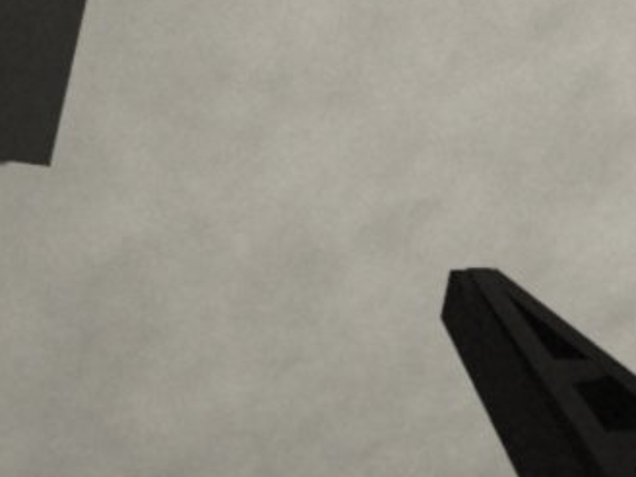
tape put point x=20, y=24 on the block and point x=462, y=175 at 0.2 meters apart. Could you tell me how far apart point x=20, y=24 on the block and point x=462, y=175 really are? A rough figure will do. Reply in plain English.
A string stretched from point x=20, y=24 on the block to point x=462, y=175 would measure 0.2 meters.

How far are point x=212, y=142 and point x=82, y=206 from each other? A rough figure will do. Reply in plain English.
The straight-line distance between point x=212, y=142 and point x=82, y=206 is 0.05 meters.

